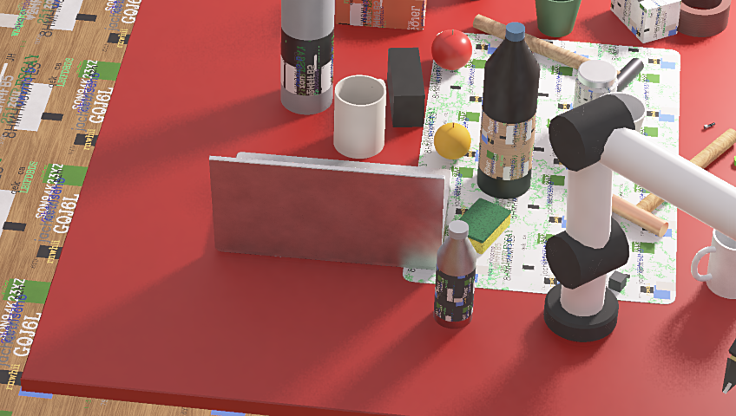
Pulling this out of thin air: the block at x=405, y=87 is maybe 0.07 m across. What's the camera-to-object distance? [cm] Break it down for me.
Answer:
Real size ≈ 5.9 cm
Endpoints: (388, 87), (423, 87)
Size in pixels = 423 - 388 = 35 px
Focal length ≈ 2560 px
Depth = focal length · real size / size in pixels = 2560 · 5.9 / 35 = 431.5 cm
